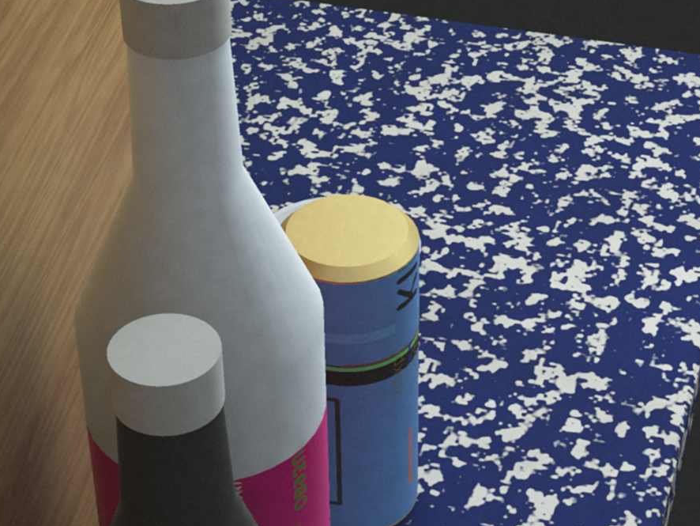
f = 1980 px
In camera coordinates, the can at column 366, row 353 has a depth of 72.7 centimeters.
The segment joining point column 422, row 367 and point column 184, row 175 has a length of 33.2 centimeters.
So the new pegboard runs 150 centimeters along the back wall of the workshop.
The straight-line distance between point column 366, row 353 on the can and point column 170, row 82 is 21.3 centimeters.
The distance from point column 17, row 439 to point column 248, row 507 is 7.8 centimeters.
